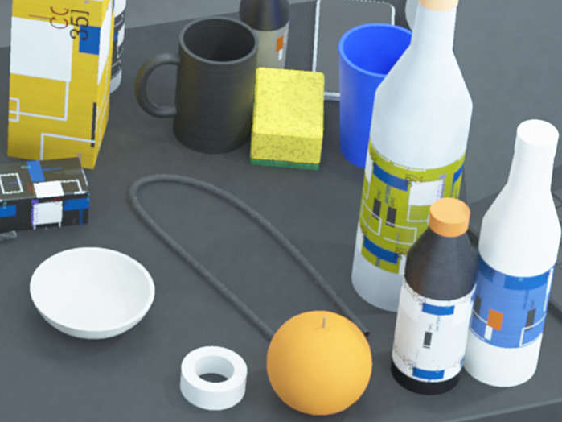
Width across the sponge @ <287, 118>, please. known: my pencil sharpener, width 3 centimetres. ~6 centimetres
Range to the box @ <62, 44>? ~238 centimetres
